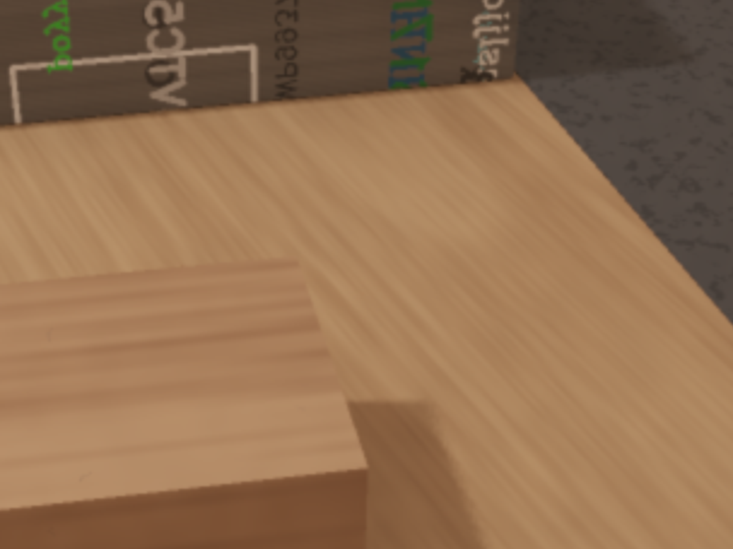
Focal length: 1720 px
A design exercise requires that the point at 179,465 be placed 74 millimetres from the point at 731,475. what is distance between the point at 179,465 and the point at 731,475 73 millimetres.
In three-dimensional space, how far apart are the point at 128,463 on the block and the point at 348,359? 58 millimetres.
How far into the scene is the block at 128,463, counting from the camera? 174 millimetres.
